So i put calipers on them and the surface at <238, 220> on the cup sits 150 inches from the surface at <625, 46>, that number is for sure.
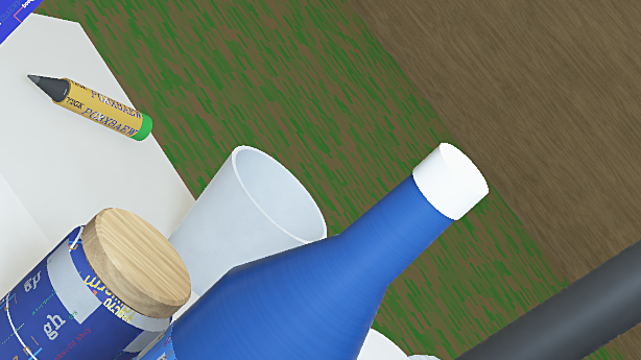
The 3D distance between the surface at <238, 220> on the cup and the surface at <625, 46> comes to 150 inches.
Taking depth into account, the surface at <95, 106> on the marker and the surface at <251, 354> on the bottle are 25.5 inches apart.
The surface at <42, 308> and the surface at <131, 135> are 17.9 inches apart.
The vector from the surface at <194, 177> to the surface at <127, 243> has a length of 111.9 inches.
